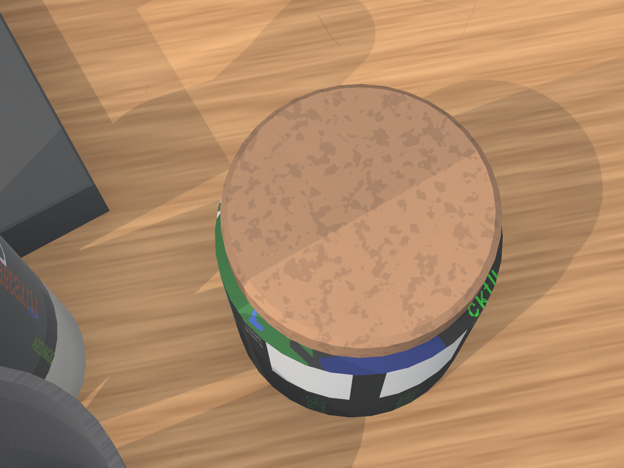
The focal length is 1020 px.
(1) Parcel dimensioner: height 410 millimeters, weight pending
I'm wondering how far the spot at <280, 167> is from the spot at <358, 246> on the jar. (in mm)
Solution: 30 millimeters
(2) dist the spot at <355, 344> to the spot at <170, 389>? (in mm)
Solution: 112 millimeters
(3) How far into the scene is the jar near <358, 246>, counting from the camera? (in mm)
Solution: 259 millimeters
